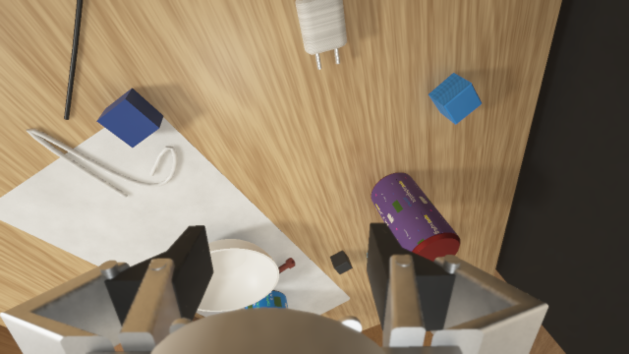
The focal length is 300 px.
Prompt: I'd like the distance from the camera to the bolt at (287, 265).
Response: 469 millimeters or so.

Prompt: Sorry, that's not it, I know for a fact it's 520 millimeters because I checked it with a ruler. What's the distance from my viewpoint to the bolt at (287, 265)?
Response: It's 520 millimeters.

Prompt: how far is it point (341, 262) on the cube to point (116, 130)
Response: 401 millimeters

